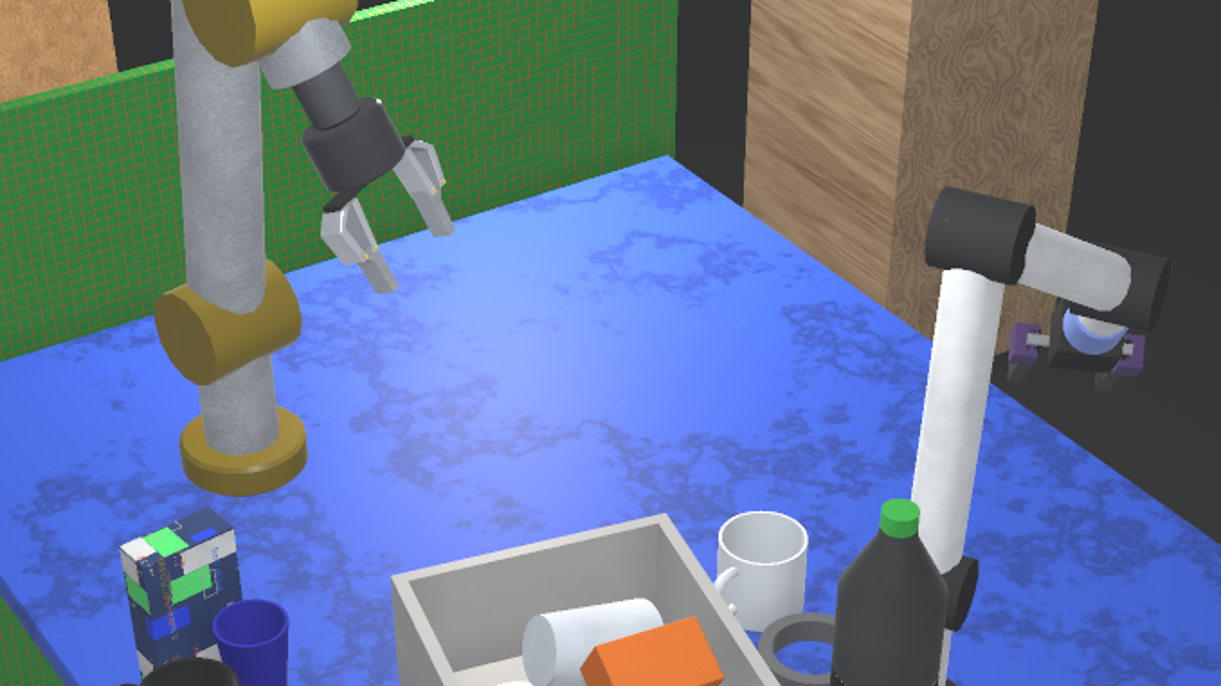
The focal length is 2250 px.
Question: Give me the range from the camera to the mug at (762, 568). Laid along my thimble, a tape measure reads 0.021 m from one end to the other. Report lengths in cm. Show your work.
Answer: Actual span ≈ 8.2 cm
Endpoints: (716, 568), (804, 574)
Span in pixels = √((804 - 716)² + (574 - 568)²) = 88 px
Depth = focal length · actual span / span in pixels = 2250 · 8.2 / 88 = 209.7 cm
